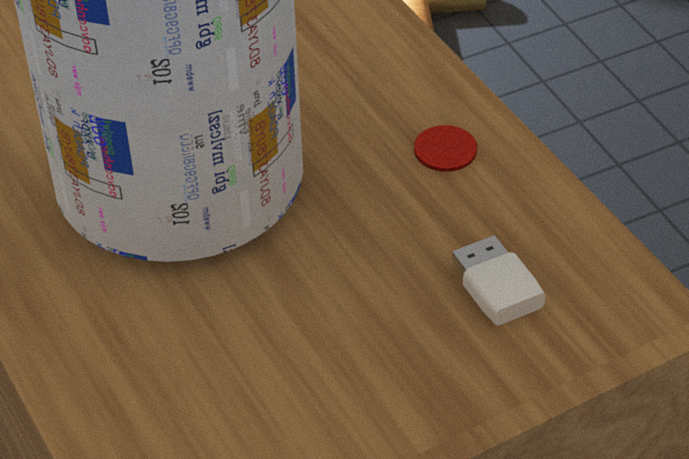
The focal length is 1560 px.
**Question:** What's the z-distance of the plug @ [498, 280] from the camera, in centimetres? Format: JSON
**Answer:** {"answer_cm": 44}

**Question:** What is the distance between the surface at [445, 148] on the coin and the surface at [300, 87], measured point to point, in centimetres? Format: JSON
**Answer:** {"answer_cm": 5.6}

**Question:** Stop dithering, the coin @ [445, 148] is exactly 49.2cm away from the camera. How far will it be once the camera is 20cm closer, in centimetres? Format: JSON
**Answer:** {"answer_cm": 29.2}

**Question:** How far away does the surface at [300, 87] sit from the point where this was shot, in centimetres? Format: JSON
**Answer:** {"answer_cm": 51.7}

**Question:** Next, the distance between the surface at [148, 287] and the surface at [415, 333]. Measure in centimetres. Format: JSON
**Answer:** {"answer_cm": 8}

